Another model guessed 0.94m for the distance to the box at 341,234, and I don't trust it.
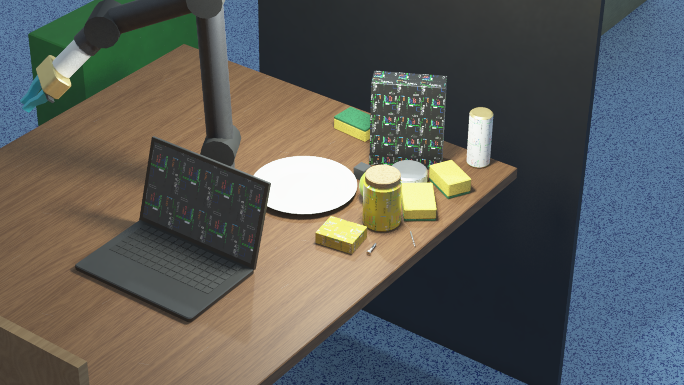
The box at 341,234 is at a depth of 3.23m.
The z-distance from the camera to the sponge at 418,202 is 3.33m.
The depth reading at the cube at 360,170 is 3.44m.
